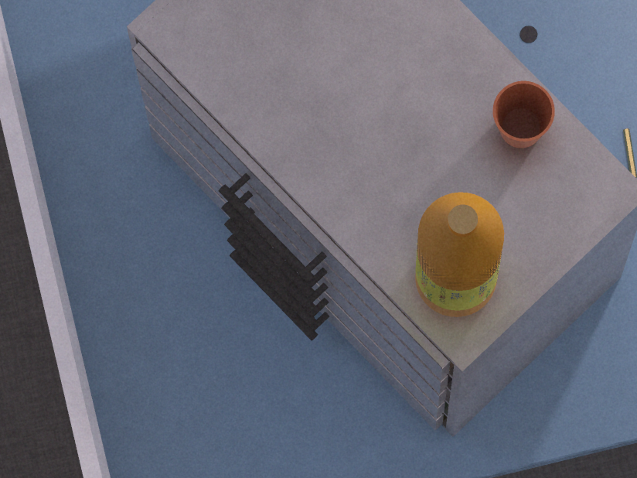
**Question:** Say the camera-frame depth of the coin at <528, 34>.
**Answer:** about 4.94 meters

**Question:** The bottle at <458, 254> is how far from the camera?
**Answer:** about 4.14 meters

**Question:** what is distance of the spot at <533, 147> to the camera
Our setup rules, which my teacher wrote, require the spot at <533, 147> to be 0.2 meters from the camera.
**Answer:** about 4.43 meters

